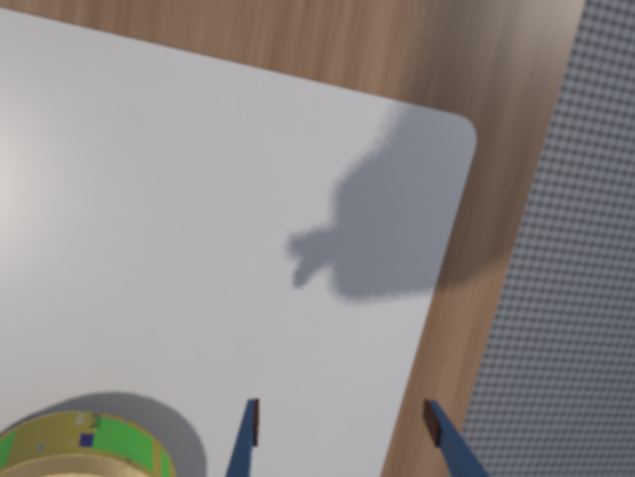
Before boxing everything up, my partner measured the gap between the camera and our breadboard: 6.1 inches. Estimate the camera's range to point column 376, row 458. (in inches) Approx. 10.8 inches
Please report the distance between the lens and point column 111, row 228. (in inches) Approx. 8 inches
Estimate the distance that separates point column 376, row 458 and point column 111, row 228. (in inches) Approx. 6.6 inches
